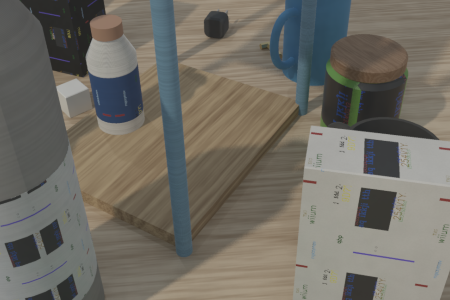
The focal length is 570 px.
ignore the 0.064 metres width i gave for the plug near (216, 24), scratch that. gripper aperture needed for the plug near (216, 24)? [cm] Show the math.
Distance from the camera ≈ 76.3 cm
Endpoints: (203, 23), (228, 23)
Apparent size = 228 - 203 = 25 px
Real size = distance from the camera * apparent size / focal length = 76.3 * 25 / 570 = 3.3 cm
